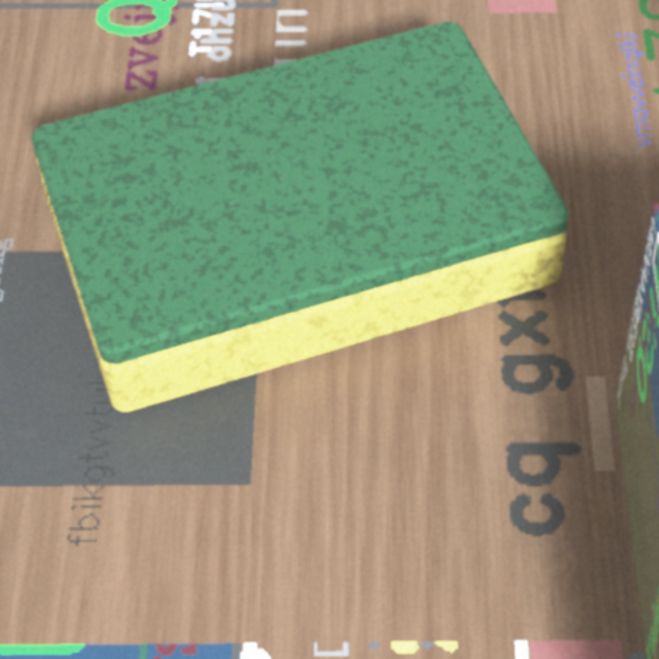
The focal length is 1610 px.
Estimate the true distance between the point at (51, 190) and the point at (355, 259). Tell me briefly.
I'd say 73 millimetres.
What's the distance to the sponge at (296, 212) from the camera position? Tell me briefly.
The camera is 363 millimetres from the sponge at (296, 212).
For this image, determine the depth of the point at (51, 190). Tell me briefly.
369 millimetres.
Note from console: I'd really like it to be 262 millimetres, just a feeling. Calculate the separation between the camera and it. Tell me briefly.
It's about 369 millimetres away.
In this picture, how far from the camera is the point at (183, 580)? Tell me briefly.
Its depth is about 336 millimetres.
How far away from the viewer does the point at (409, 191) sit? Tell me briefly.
The point at (409, 191) sits about 365 millimetres away.
